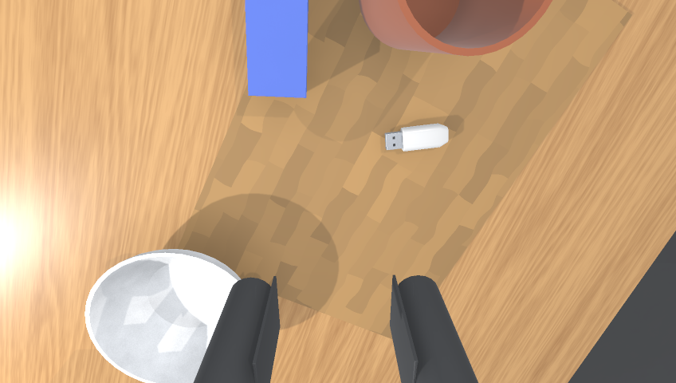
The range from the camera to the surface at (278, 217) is 0.299 m.
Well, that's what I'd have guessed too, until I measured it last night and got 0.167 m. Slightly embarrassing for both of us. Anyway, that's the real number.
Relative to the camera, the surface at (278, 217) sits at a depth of 0.167 m.
